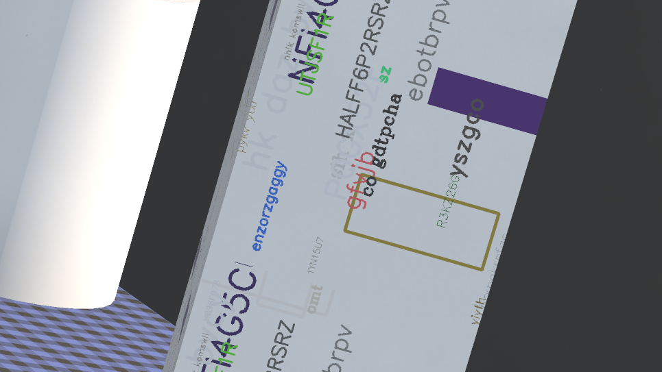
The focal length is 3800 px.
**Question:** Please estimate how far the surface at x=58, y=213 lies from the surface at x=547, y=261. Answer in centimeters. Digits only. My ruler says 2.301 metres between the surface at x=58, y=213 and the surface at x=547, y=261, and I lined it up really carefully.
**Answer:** 230.1

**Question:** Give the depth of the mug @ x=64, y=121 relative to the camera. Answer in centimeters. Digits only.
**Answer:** 117.4

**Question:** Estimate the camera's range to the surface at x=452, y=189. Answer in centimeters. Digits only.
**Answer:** 86.2

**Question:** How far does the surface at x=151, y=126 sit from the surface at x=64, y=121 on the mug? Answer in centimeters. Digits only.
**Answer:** 3.6

